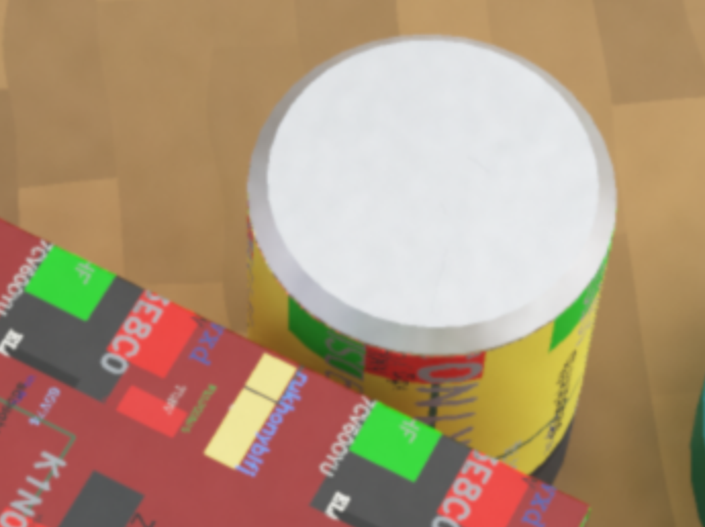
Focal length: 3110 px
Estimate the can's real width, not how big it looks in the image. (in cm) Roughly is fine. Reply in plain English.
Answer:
About 7 cm.
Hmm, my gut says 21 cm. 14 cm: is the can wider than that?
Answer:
No
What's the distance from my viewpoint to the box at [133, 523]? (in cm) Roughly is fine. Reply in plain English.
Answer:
The box at [133, 523] sits about 59 cm away.
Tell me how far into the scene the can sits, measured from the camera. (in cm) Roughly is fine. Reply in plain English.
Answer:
Approximately 61 cm.
